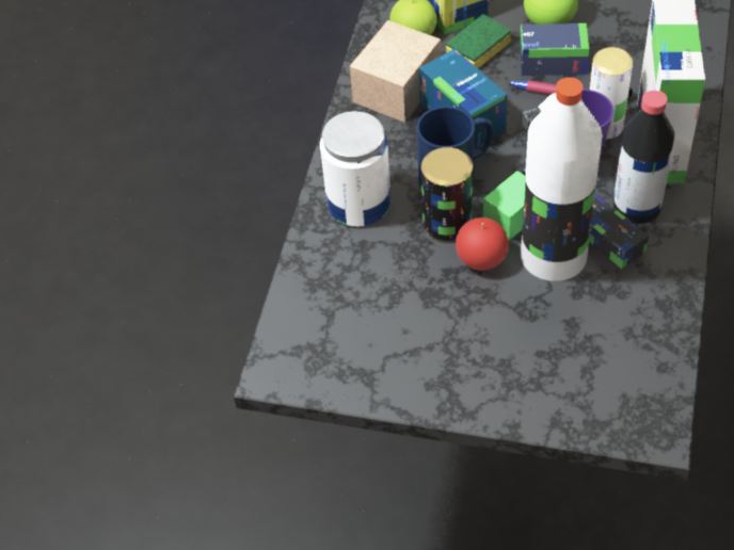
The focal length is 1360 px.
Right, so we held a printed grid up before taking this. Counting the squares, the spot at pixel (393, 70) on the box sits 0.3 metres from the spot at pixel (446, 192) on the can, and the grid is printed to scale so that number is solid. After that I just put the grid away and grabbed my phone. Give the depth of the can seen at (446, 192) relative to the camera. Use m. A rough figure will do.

1.9 metres

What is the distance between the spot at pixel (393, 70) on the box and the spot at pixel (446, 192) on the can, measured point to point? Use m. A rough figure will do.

0.3 metres

